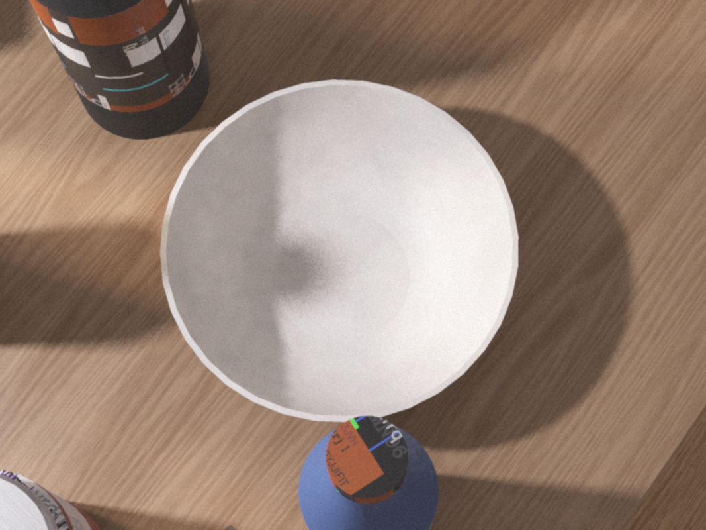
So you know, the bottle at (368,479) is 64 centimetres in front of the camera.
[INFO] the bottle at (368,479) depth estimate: 64 centimetres.
